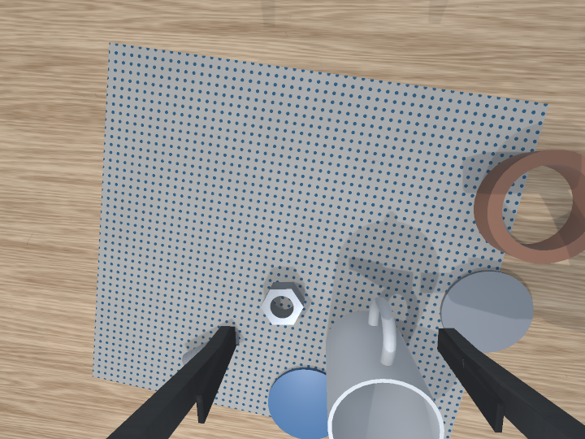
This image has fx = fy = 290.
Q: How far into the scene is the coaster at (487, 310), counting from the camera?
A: 29.4 centimeters
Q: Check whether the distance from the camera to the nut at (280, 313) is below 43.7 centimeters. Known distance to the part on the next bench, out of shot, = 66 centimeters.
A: yes
